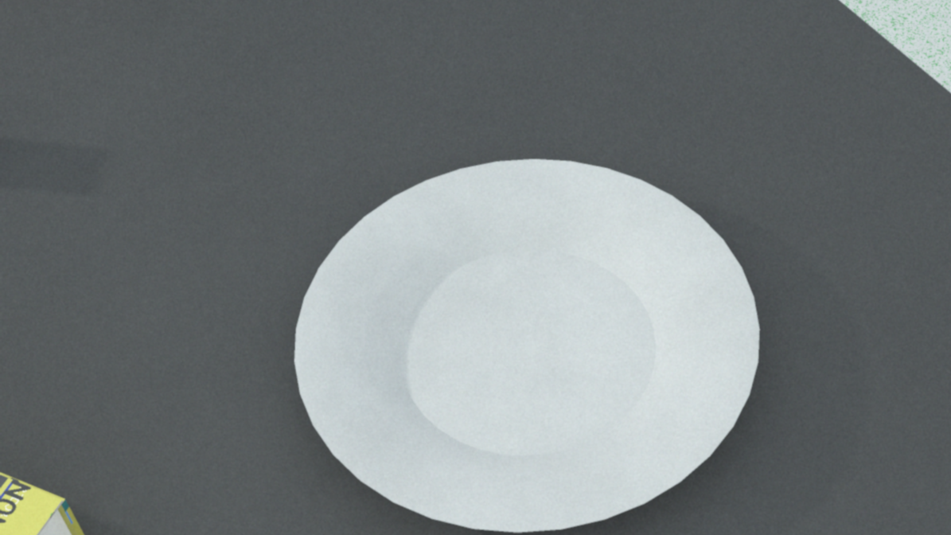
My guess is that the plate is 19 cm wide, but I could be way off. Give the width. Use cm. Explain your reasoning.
Depth ≈ 51.2 cm
Endpoints: (294, 362), (759, 328)
Apparent span = √((759 − 294)² + (362 − 328)²) = 466 px
Focal length ≈ 1590 px
Physical span = depth × apparent span / focal length = 51.2 × 466 / 1590 = 15.0 cm
